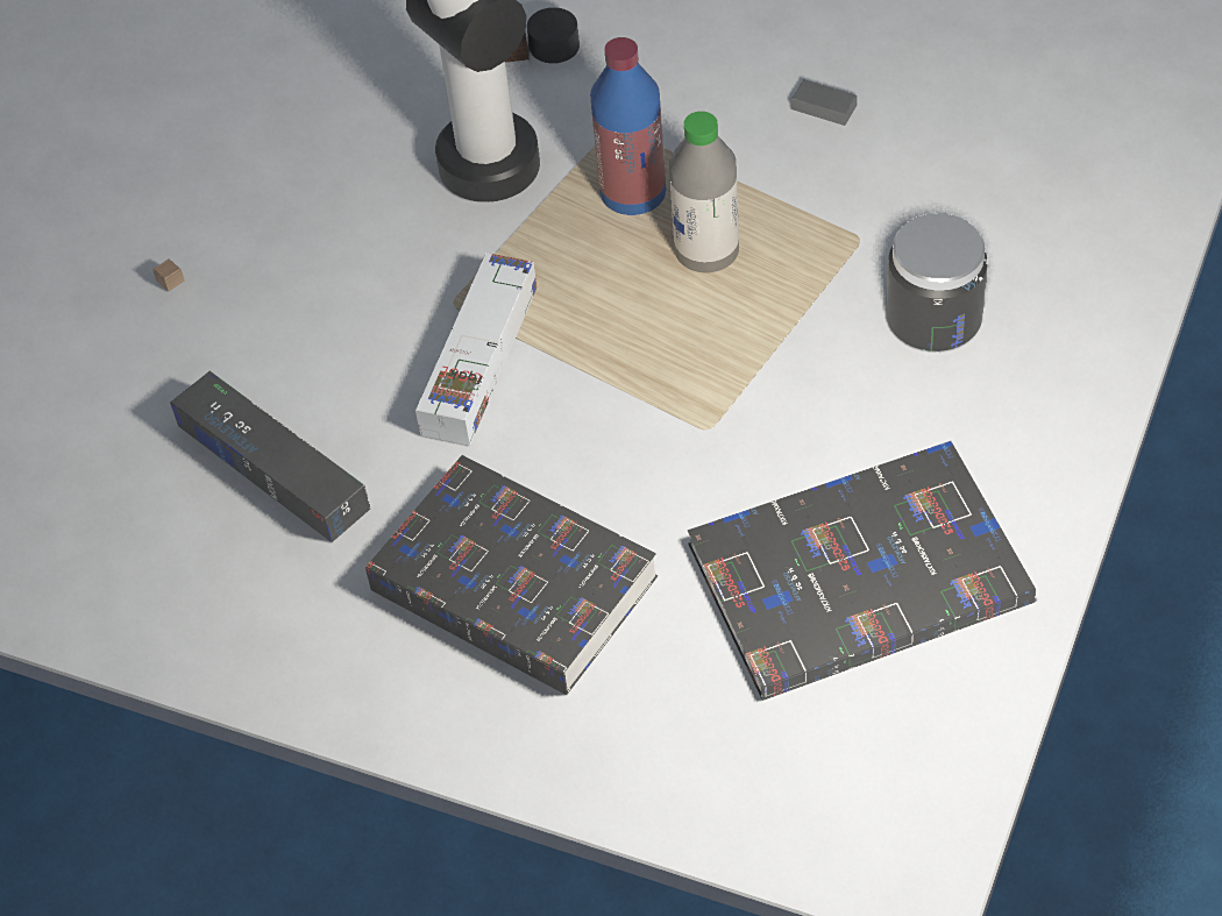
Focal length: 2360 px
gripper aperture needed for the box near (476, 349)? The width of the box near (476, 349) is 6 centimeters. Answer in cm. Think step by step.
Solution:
True size ≈ 6.0 cm (your figure)
There's nothing to calculate: the width is 6.0 cm.
